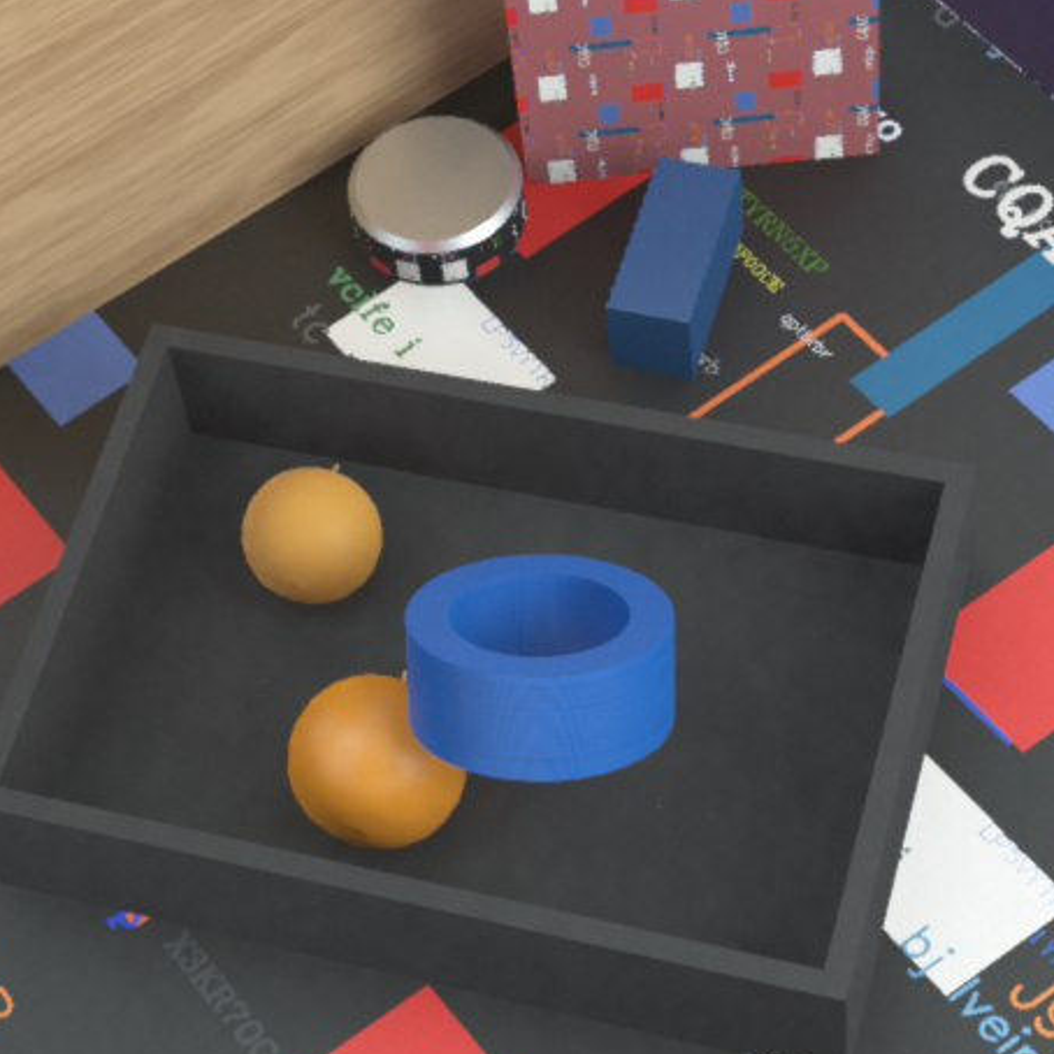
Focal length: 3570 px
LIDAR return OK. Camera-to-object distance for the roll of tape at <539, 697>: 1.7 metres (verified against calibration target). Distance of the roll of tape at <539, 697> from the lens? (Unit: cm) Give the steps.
Distance from the camera = 170.0 cm (given)
So the depth is 170.0 cm.
